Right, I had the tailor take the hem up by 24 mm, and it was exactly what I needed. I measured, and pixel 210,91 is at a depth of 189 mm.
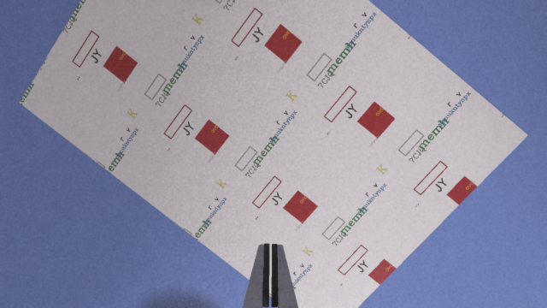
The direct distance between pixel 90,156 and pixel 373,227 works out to 161 mm.
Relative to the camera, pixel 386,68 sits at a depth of 180 mm.
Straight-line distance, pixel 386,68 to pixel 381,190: 63 mm.
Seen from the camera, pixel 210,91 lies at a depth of 189 mm.
